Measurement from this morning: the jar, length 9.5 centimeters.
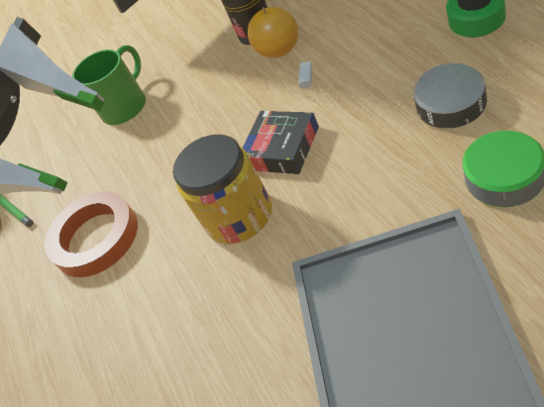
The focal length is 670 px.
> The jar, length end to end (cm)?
9.5
